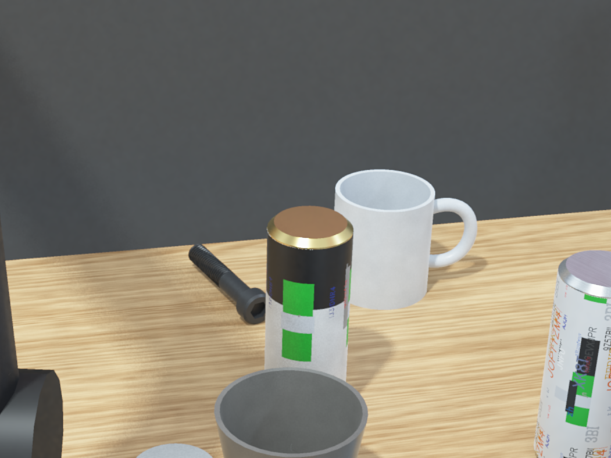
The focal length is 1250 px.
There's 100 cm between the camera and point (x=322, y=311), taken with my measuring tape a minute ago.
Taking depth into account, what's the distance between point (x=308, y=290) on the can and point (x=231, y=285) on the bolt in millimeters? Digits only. 235
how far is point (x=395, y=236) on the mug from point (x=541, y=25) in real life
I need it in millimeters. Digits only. 458
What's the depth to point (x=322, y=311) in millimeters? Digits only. 1000
